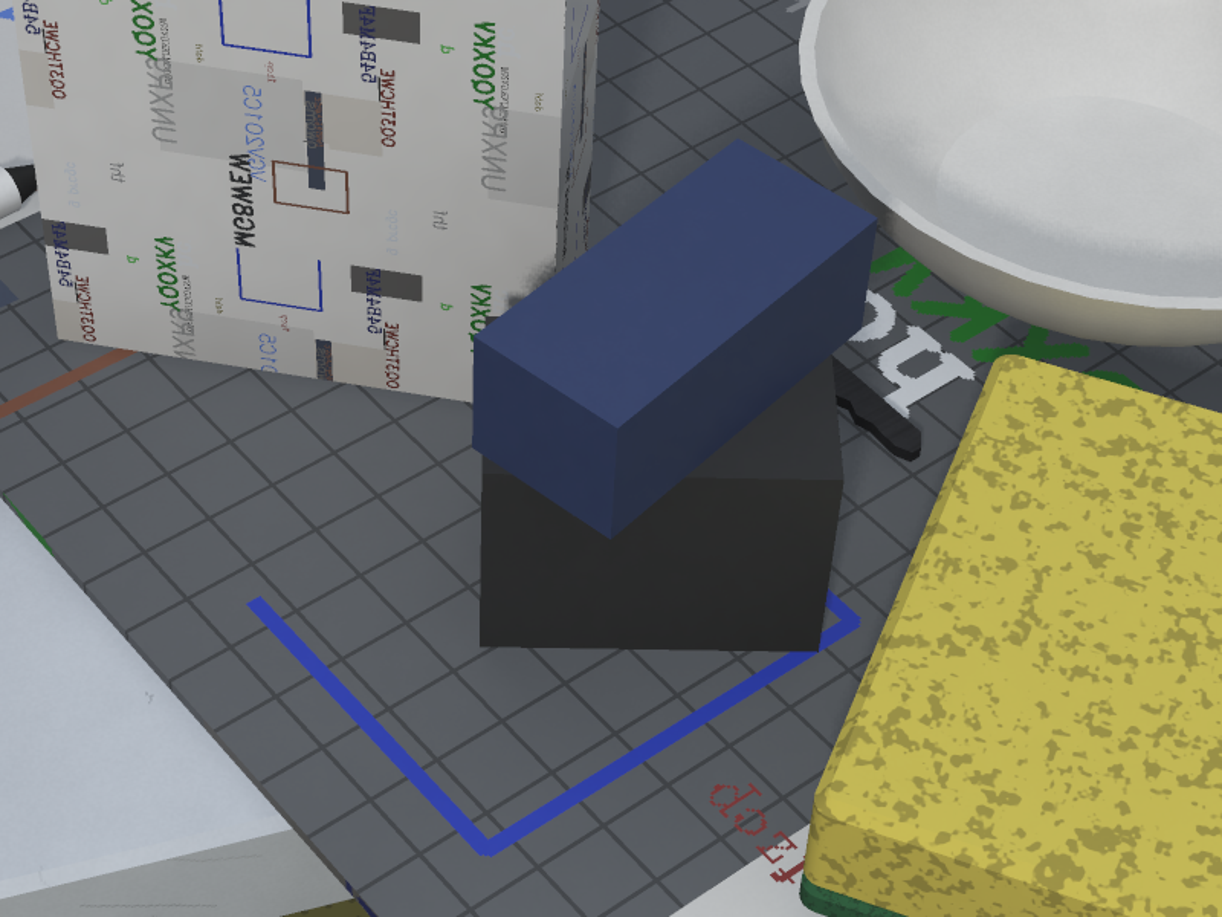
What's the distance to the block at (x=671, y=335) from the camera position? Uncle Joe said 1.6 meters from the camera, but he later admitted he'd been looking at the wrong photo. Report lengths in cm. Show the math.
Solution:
Real size ≈ 7.1 cm
Edge pixels: (505, 468), (833, 192)
Size in the image = √((833 − 505)² + (468 − 192)²) = 429 px
Focal length ≈ 2830 px
Distance = focal length × real size ÷ size in the image = 2830 × 7.1 ÷ 429 = 46.8 cm
